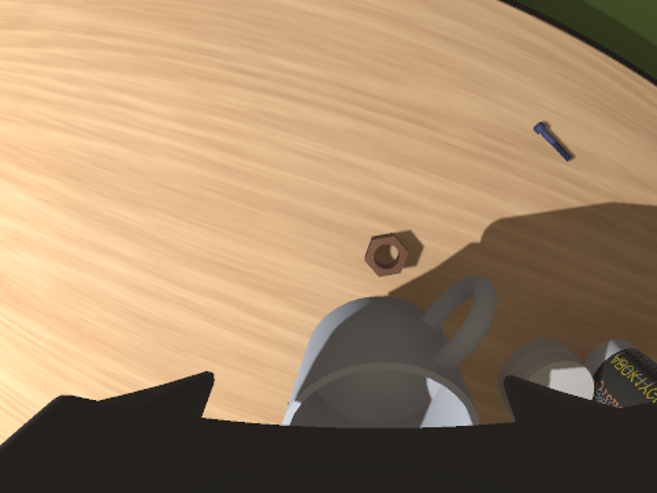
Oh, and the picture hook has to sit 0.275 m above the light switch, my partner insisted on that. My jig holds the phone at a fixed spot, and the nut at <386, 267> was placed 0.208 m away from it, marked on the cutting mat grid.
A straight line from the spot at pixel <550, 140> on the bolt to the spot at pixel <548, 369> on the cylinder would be 0.119 m long.
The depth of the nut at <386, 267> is 0.208 m.
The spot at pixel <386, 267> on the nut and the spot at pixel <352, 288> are 0.023 m apart.
